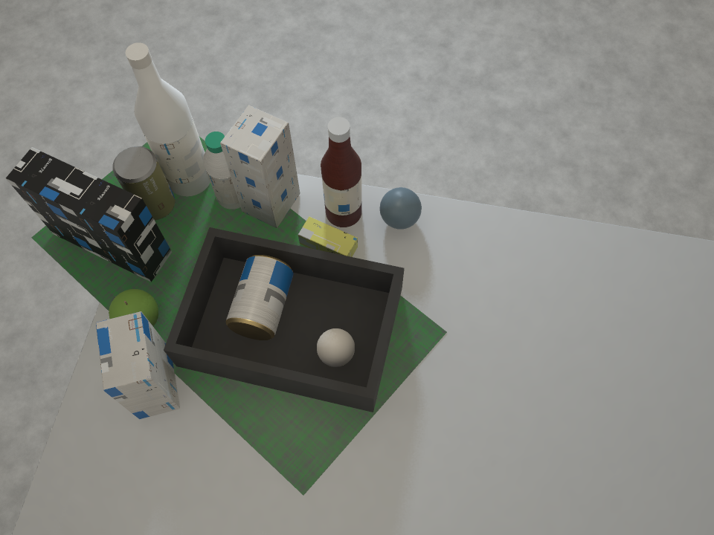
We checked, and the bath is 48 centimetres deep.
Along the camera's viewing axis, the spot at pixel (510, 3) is 244 centimetres out.
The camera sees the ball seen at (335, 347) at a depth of 99.6 centimetres.
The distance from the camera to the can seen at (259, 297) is 101 centimetres.
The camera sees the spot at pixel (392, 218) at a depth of 109.7 centimetres.
